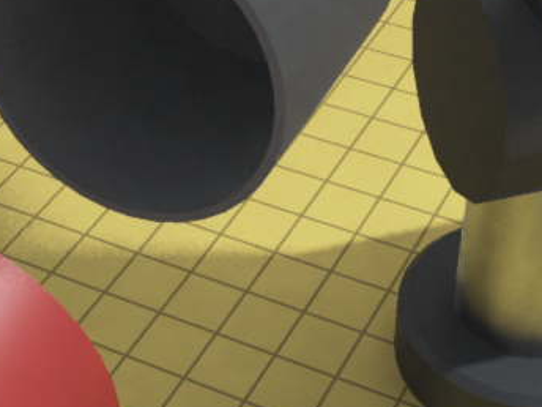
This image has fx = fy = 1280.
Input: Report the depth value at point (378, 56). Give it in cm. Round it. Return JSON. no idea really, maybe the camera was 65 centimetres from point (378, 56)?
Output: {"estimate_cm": 76}
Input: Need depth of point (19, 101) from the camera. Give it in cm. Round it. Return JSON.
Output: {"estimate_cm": 36}
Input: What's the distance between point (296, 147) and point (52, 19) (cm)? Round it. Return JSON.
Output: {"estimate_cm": 33}
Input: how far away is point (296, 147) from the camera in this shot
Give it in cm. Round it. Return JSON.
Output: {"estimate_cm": 69}
